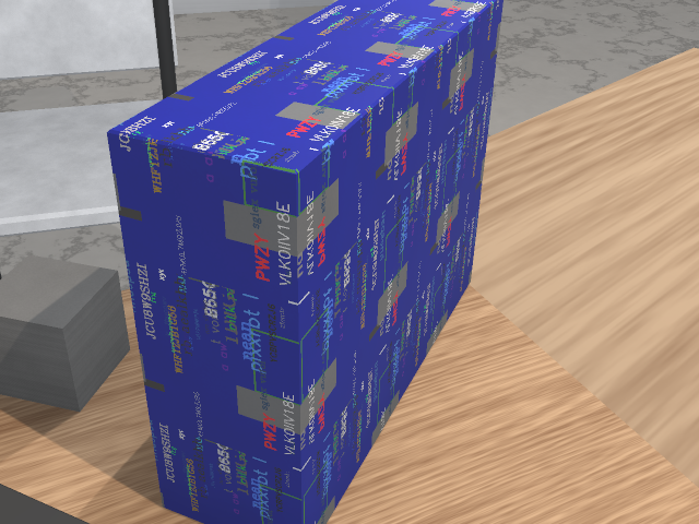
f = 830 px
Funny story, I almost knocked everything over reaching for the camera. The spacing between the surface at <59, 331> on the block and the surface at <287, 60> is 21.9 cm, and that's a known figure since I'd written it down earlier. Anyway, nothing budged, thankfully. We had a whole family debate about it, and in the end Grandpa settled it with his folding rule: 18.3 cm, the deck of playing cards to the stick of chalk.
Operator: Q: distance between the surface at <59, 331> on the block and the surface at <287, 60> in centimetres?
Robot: The 3D distance between the surface at <59, 331> on the block and the surface at <287, 60> comes to 21.9 cm.
